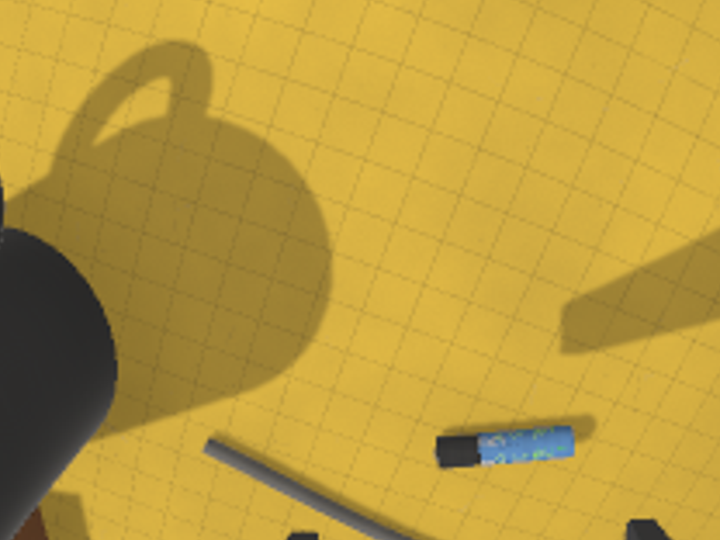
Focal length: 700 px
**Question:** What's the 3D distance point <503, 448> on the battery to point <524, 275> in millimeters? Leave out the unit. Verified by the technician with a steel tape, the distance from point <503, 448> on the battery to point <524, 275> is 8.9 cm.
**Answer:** 89

